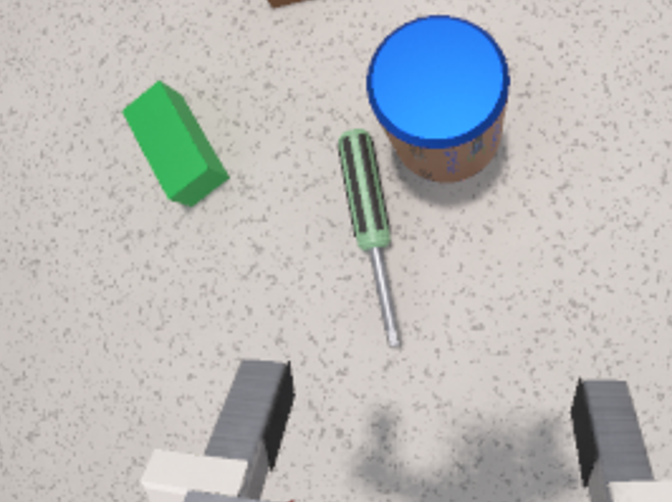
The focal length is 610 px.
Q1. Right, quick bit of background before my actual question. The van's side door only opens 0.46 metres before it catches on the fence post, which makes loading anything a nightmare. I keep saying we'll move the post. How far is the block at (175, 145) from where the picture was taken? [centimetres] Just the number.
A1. 40.7

